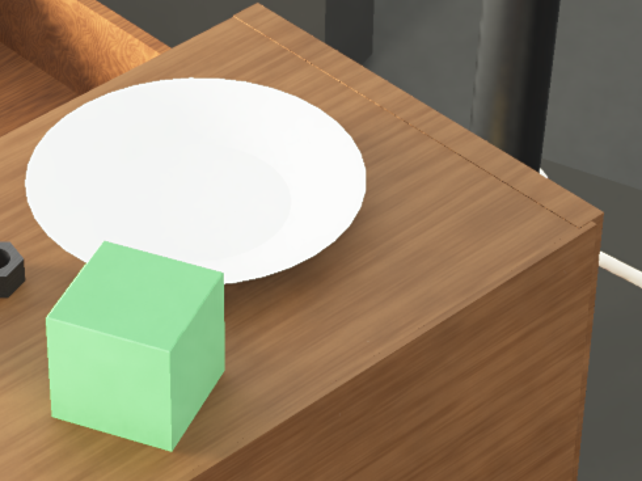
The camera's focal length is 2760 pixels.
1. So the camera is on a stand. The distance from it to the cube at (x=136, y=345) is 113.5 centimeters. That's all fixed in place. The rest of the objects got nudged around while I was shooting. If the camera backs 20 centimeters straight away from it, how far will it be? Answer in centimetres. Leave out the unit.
133.5
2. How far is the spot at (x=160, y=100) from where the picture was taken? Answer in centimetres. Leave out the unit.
133.8
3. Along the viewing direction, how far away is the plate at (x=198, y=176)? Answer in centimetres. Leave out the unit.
130.9
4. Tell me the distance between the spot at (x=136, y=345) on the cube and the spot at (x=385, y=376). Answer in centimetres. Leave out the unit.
13.8
